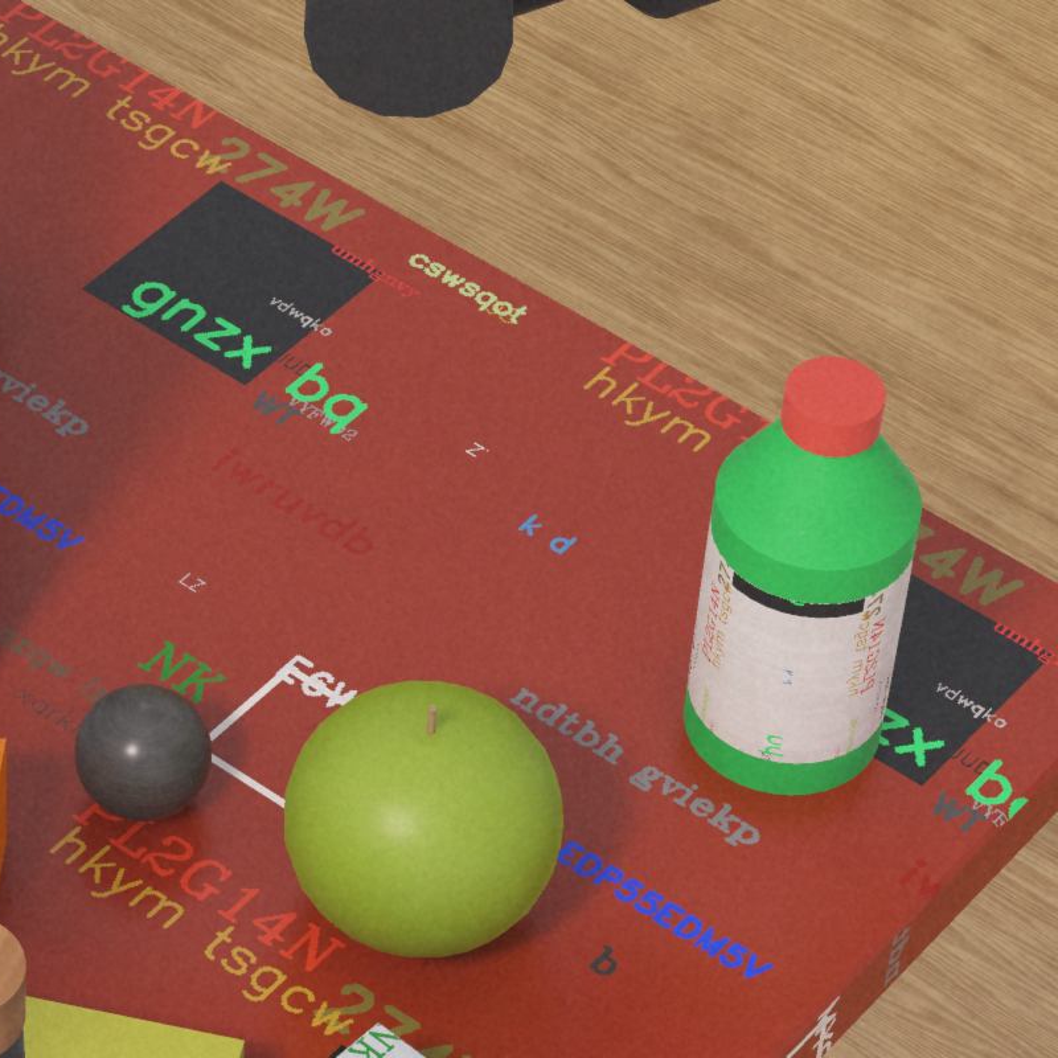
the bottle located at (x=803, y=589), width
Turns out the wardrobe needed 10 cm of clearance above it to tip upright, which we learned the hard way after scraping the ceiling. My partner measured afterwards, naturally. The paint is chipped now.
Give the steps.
Distance ≈ 149.3 cm
Endpoints: (705, 558), (906, 592)
Span in the image = √((906 - 705)² + (592 - 558)²) = 204 px
Focal length ≈ 4890 px
True span = distance × span in the image / focal length = 149.3 × 204 / 4890 = 6.2 cm
